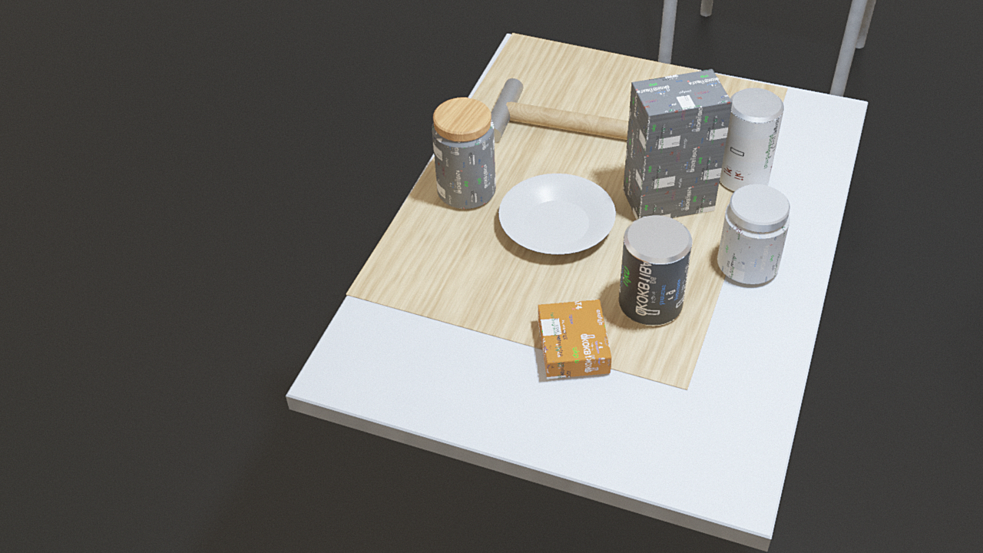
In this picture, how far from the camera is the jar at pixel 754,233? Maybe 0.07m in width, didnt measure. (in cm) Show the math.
Physical size ≈ 7.0 cm
Edge pixels: (722, 226), (784, 241)
Size in the image = sqrt((784 - 722)^2 + (241 - 226)^2) = 64 px
Focal length ≈ 1100 px
Depth = focal length * physical size / size in the image = 1100 * 7.0 / 64 = 120.3 cm
